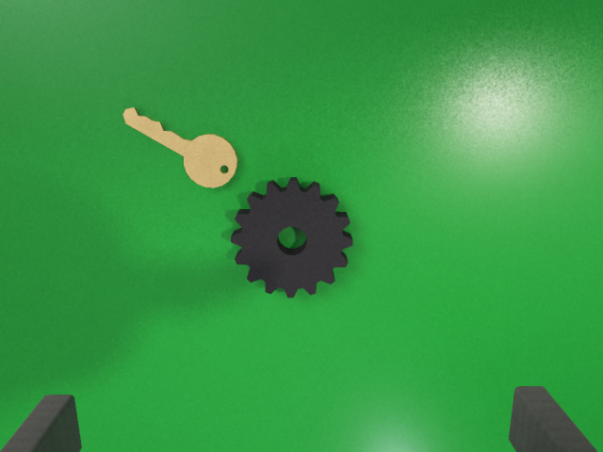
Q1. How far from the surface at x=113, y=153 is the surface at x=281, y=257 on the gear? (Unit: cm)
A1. approx. 9.3 cm

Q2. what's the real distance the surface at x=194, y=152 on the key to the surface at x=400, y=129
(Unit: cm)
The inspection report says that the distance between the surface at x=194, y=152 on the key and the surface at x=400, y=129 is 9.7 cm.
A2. 9.7 cm

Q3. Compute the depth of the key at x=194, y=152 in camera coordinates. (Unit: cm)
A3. approx. 23.5 cm

